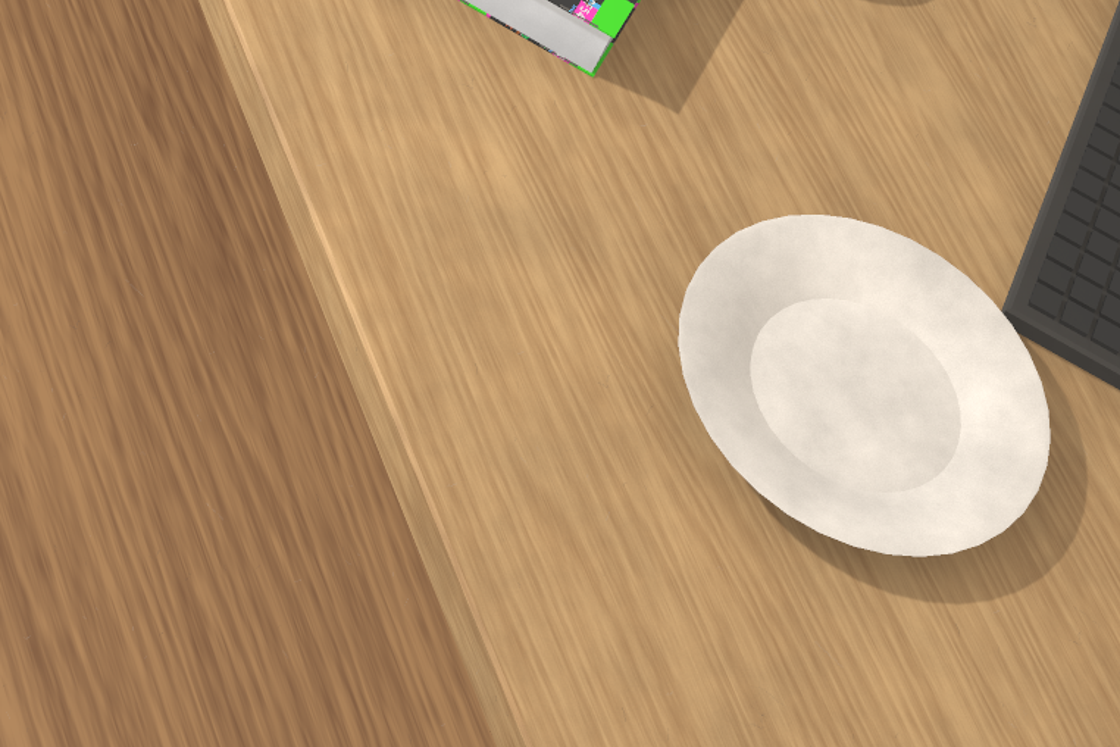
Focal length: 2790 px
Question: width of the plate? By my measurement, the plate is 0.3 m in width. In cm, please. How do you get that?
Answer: Real span = 30.0 cm (from the question)
No estimate is needed, so the answer is 30.0 cm.
